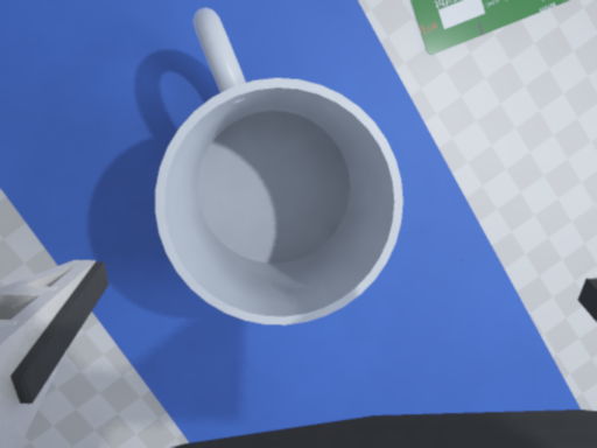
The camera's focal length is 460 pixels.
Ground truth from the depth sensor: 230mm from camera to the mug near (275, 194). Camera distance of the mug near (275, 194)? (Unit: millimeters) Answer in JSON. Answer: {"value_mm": 230}
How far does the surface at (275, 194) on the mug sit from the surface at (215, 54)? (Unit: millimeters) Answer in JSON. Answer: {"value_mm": 89}
